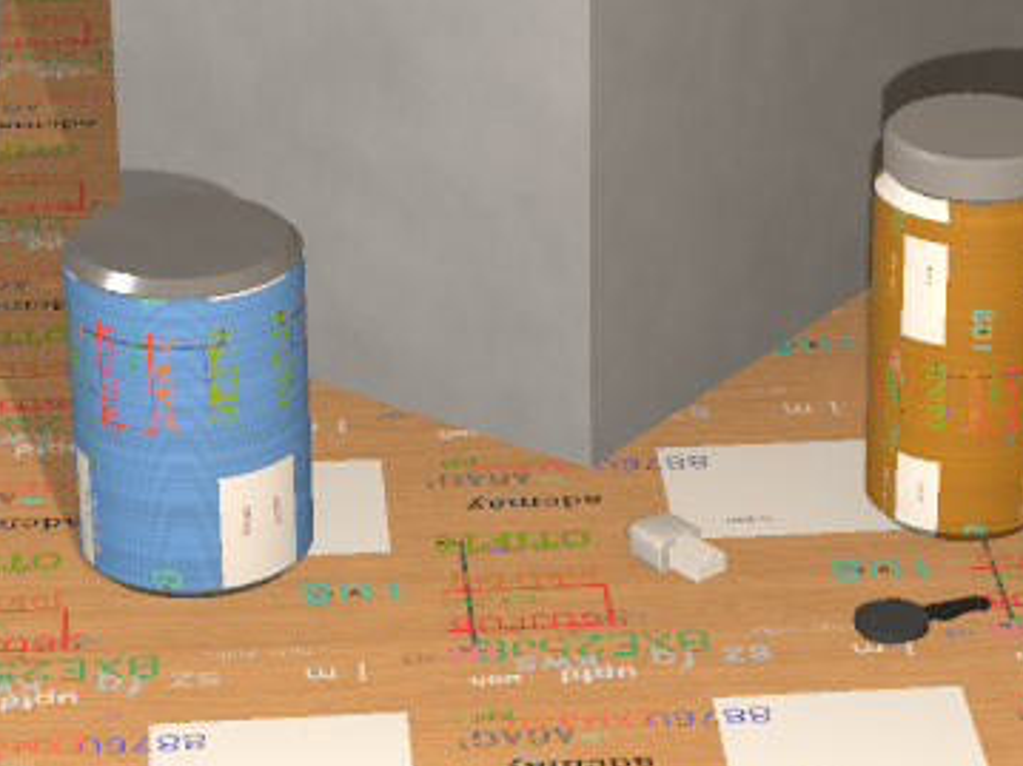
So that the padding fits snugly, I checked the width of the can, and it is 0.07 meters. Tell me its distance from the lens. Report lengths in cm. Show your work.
Physical size = 7.0 cm (as stated)
Opposite edges: (73, 400), (307, 391)
Size in the image = sqrt((307 - 73)^2 + (400 - 391)^2) = 234 px
Focal length ≈ 4330 px
Distance from the camera = focal length * physical size / size in the image = 4330 * 7.0 / 234 = 129.5 cm
